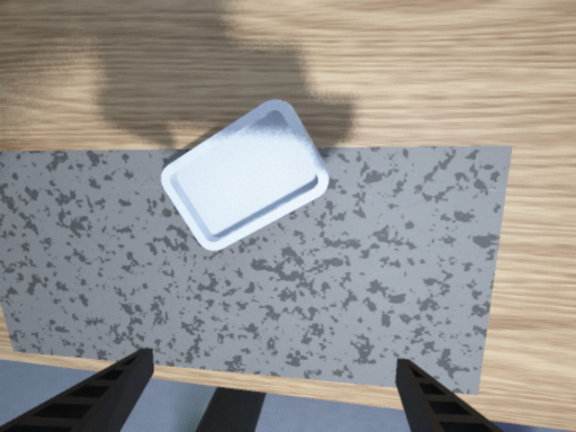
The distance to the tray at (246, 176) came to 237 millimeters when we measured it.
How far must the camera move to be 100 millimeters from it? 137 millimeters
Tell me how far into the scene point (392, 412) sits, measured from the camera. 1082 millimeters
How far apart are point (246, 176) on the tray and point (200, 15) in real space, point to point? 98 millimeters
